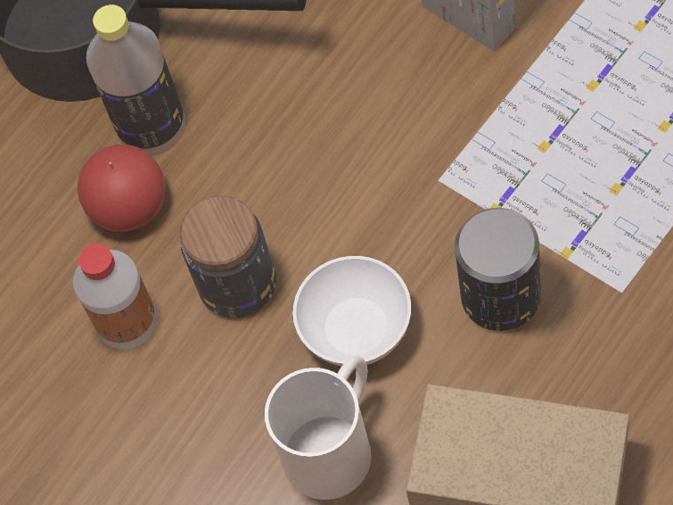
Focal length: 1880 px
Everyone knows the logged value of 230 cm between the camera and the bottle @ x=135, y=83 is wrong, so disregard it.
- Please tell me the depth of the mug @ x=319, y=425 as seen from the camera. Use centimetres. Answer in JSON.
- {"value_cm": 170}
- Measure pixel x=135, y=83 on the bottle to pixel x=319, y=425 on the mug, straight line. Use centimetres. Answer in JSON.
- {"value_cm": 36}
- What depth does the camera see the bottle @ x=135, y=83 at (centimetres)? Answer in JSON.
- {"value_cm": 174}
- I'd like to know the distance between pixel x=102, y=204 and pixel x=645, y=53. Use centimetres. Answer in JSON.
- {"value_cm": 55}
